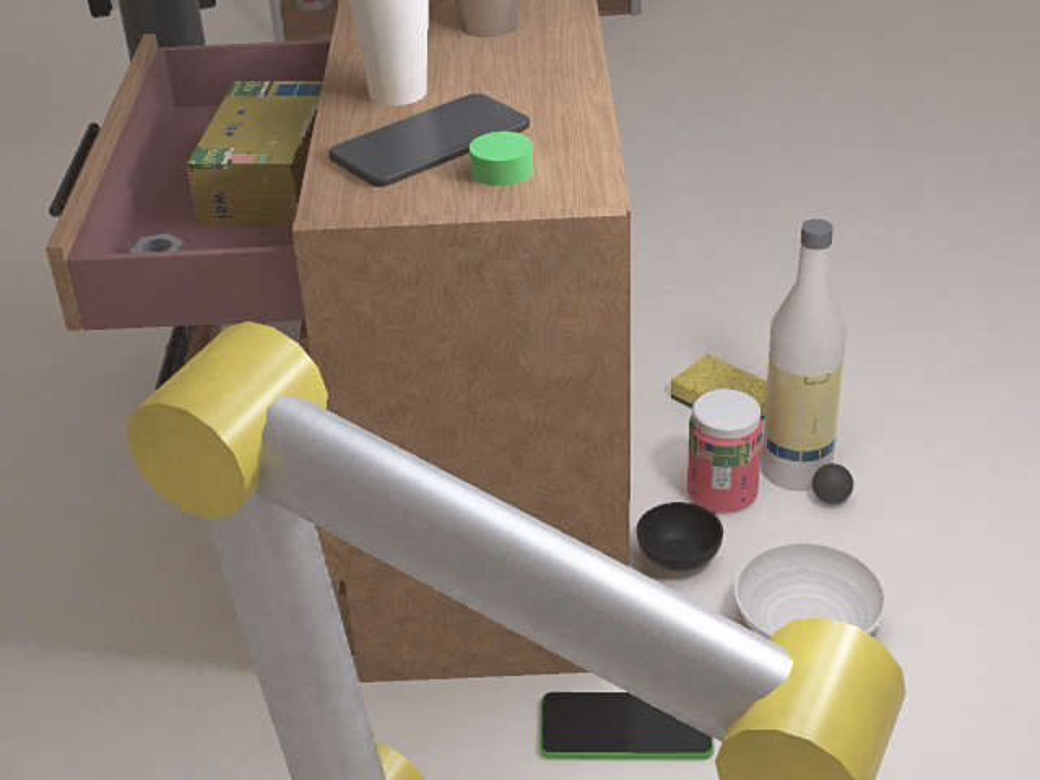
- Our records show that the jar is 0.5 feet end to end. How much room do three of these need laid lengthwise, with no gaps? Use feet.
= 1.5
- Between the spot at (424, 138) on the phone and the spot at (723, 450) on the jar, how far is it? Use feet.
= 1.9
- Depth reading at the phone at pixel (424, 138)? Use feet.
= 4.8
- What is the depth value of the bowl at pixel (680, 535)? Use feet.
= 6.1
